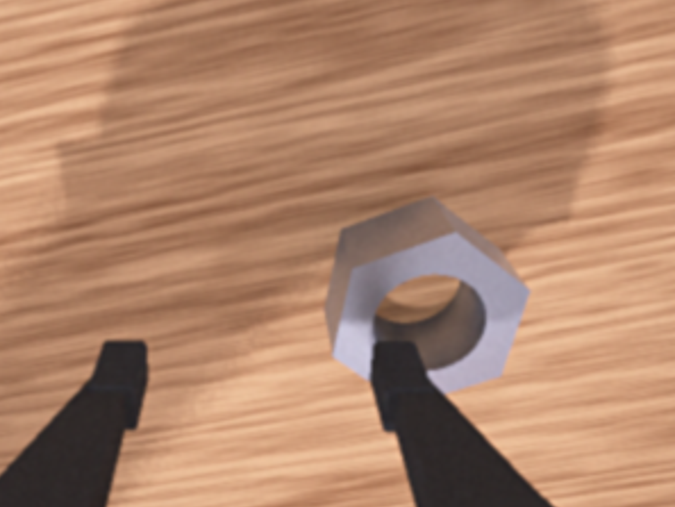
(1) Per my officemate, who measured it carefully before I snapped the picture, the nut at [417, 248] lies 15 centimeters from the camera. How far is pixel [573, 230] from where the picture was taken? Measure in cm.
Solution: 17.7 centimetres
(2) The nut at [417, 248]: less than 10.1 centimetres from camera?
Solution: no
